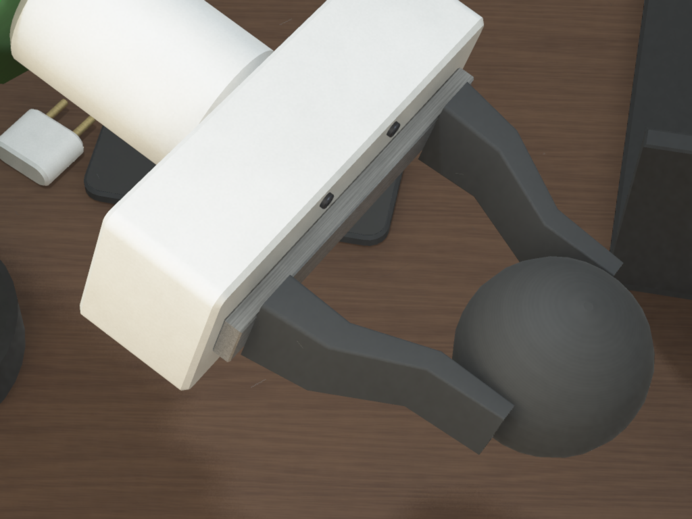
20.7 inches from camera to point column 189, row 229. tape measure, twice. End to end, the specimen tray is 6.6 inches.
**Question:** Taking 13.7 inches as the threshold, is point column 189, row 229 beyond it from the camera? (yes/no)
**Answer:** Yes

